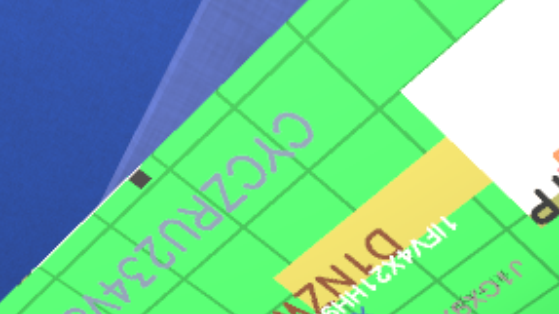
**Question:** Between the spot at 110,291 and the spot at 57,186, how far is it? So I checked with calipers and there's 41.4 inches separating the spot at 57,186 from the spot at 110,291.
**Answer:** 41.4 inches.

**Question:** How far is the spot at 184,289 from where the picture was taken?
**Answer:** Roughly 12.8 inches.

